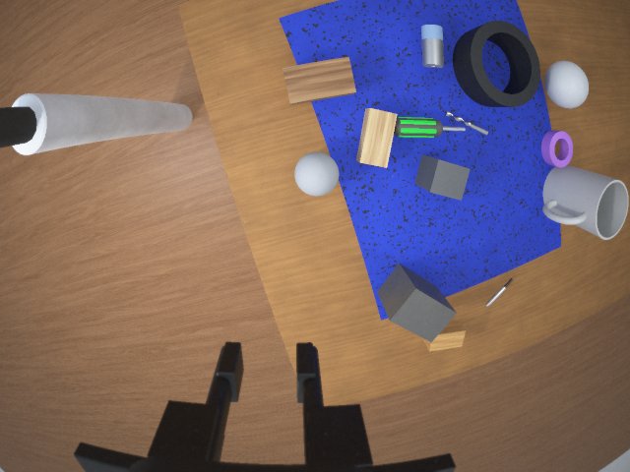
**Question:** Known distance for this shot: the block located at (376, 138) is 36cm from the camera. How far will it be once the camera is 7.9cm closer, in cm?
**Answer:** 28.1

